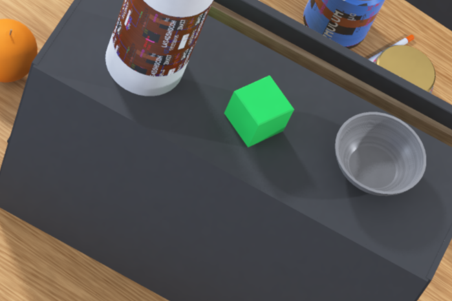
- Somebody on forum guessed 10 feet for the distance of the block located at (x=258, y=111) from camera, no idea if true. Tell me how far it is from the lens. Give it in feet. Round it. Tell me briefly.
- Looks like 7 feet.
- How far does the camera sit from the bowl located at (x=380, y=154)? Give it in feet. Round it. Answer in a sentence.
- That's 8 feet.
